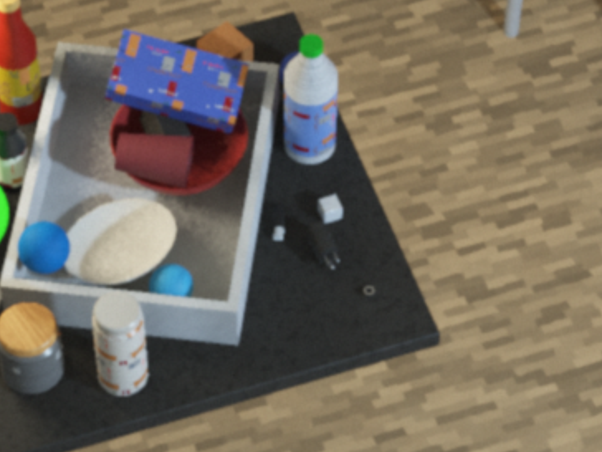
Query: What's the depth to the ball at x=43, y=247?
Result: approximately 9.9 feet
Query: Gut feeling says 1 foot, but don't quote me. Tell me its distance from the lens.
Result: approximately 9.9 feet
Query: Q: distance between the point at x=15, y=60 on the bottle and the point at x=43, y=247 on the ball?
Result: approximately 0.9 feet
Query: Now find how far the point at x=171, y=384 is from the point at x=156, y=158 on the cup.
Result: approximately 1 foot
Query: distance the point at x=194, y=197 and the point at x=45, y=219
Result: approximately 0.6 feet
